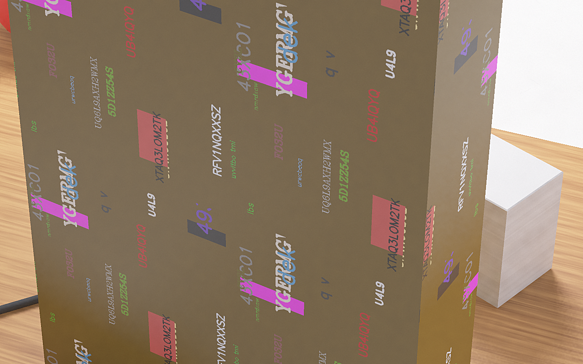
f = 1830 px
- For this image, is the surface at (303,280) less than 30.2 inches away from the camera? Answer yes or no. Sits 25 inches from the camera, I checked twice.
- Yes.
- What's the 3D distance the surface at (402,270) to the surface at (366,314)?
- 1.1 inches.
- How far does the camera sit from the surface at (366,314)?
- 24.7 inches.
